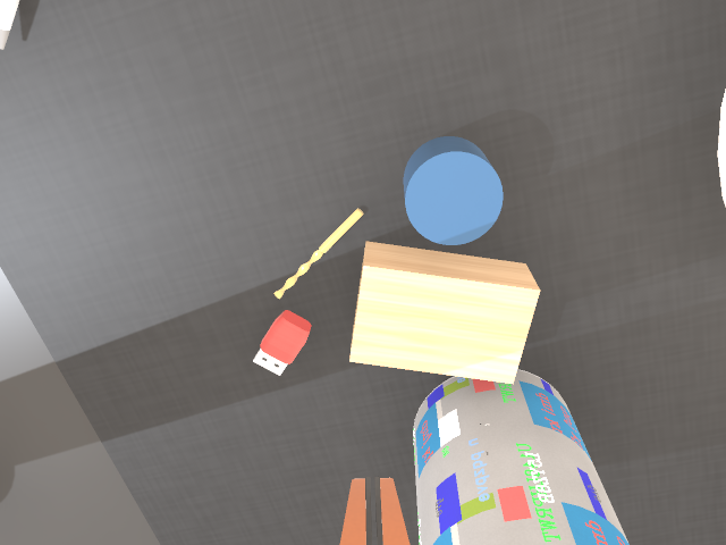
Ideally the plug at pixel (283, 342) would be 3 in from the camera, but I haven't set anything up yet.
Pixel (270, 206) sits 9 in from the camera.
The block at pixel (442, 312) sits 9 in from the camera.
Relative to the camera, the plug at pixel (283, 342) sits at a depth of 10 in.
